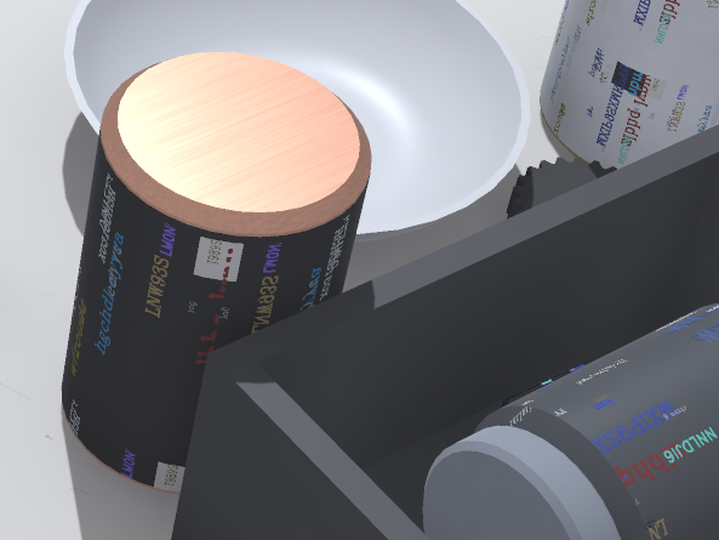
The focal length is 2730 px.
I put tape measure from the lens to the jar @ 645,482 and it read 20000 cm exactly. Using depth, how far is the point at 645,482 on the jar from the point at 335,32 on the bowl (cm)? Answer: 27.3 cm
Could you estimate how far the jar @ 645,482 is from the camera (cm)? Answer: It looks closer to 71.6 cm, so I'd double-check that 20000 cm.
